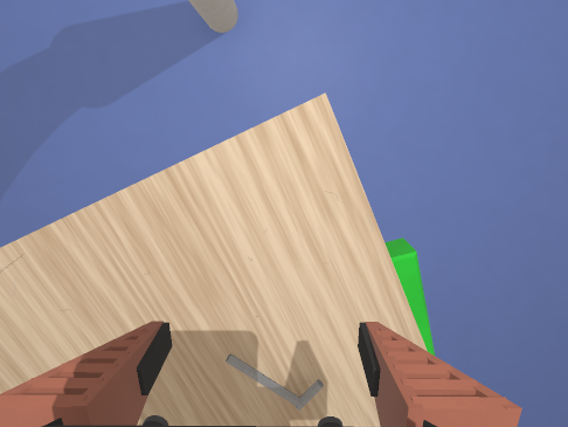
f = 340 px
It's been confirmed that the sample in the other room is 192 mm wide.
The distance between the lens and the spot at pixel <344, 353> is 236 mm.
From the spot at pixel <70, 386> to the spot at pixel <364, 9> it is 1057 mm.
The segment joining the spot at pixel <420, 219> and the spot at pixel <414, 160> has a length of 188 mm.
